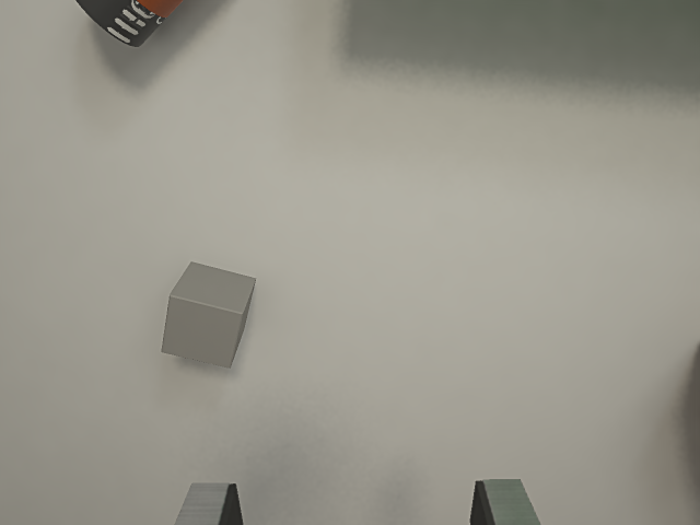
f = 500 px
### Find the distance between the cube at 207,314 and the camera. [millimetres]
193

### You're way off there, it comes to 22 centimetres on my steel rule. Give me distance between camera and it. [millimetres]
220

